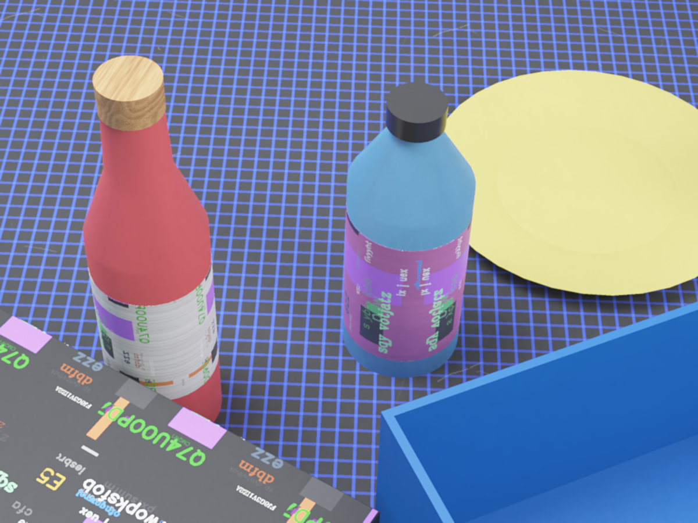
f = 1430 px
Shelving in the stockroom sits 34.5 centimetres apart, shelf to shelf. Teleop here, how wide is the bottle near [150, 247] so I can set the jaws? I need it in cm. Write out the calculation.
Distance from the camera ≈ 67.6 cm
Edge pixels: (84, 245), (209, 235)
Size in pixels = √((209 − 84)² + (245 − 235)²) = 125 px
True size = distance from the camera × size in pixels / focal length = 67.6 × 125 / 1430 = 5.9 cm
